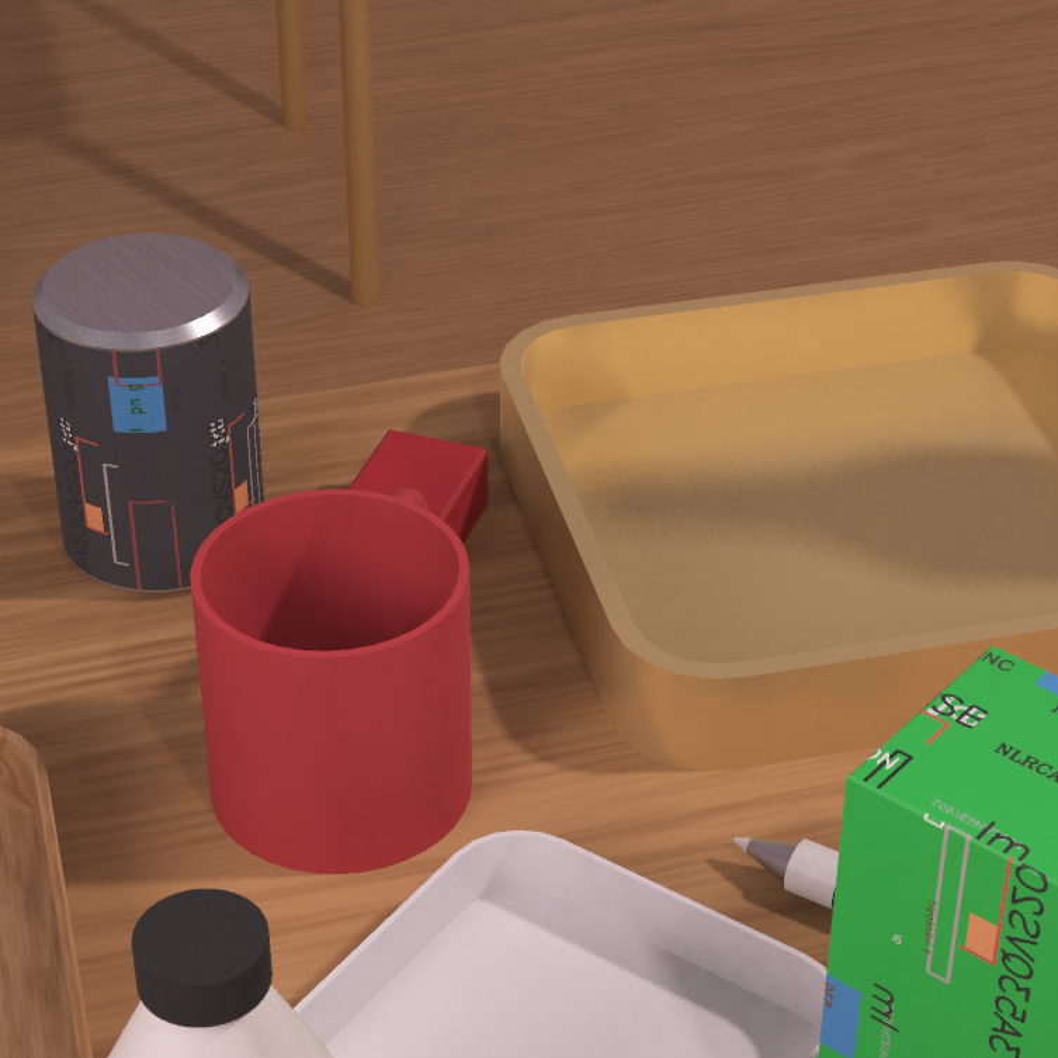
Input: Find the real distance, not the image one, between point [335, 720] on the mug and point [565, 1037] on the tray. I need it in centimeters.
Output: 11.7 cm
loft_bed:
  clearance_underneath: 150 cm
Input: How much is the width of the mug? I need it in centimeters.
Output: 8.3 cm
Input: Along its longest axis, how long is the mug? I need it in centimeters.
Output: 12.2 cm
